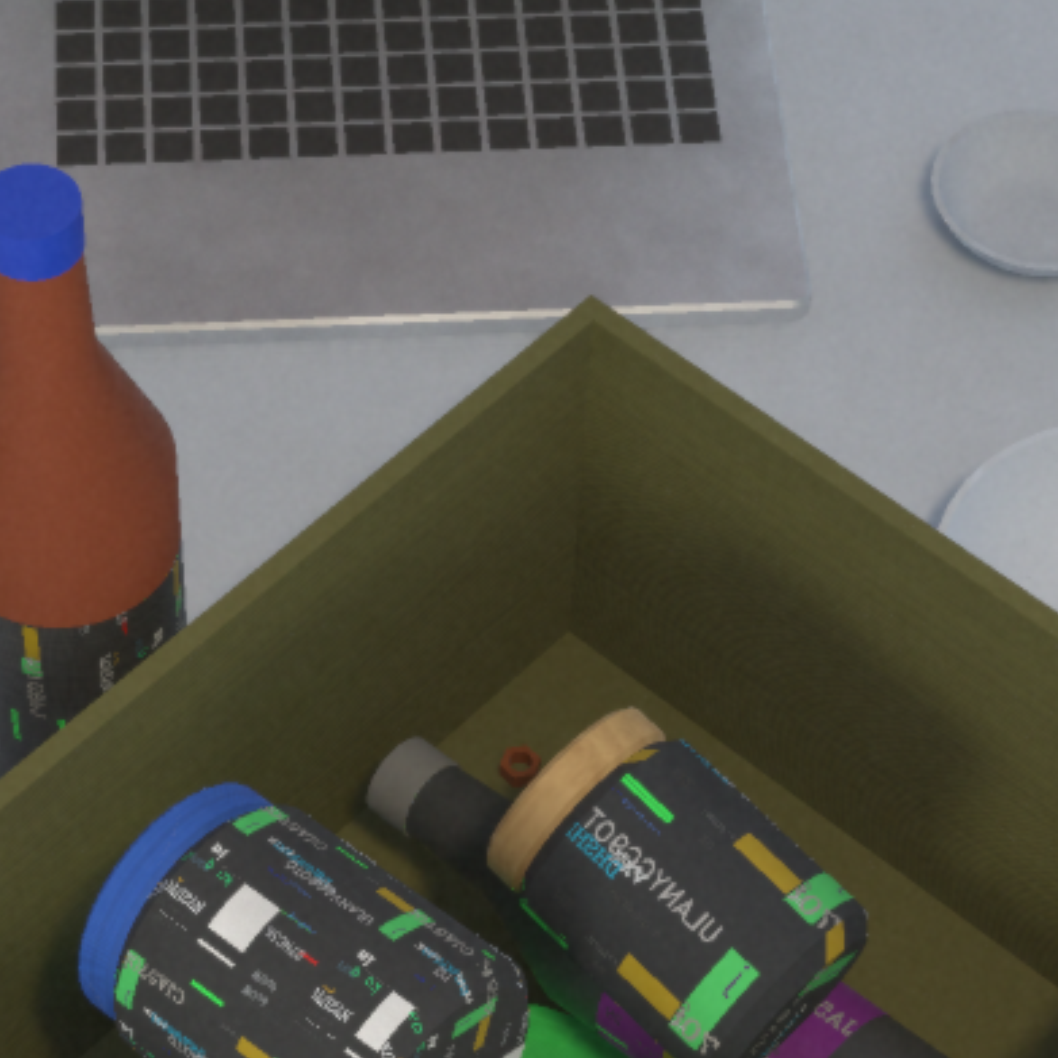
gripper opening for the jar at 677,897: 7.1cm.
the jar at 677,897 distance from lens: 112.3cm.
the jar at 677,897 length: 11.1cm.
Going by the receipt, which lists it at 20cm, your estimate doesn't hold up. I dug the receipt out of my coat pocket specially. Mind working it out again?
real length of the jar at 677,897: 20cm.
